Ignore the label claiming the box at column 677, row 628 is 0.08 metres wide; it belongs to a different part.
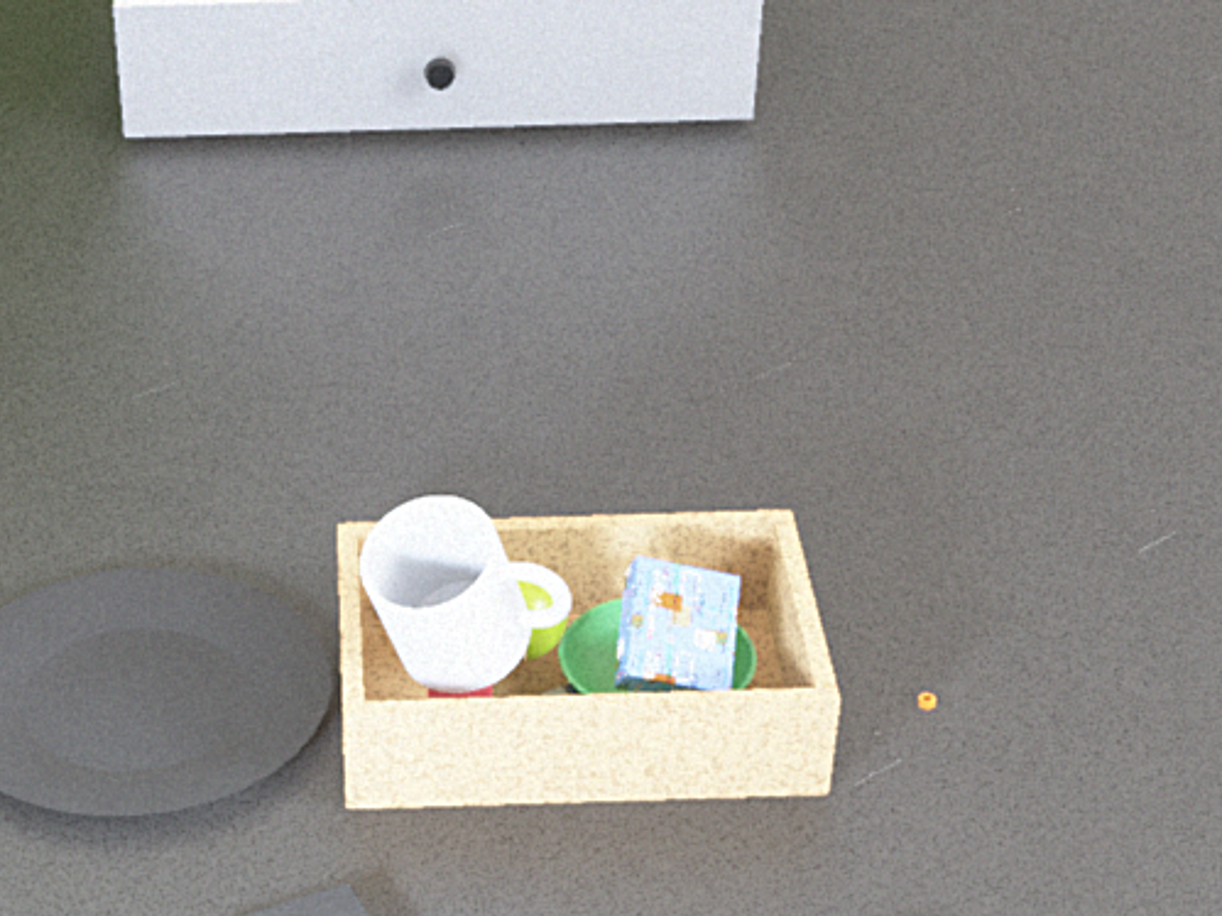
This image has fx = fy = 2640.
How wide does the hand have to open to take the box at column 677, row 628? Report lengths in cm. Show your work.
Distance ≈ 165.9 cm
Edges: (620, 623), (732, 633)
Apparent size = √((732 − 620)² + (633 − 623)²) = 112 px
Real size = distance × apparent size ÷ focal length = 165.9 × 112 ÷ 2640 = 7.0 cm
